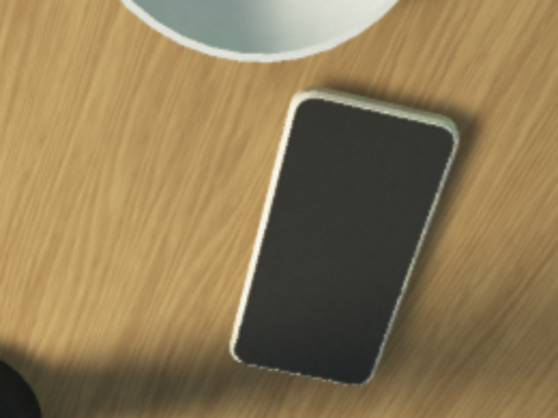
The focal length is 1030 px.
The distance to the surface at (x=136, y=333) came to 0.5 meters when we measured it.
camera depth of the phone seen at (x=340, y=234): 0.45 meters
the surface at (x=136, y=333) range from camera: 0.5 meters
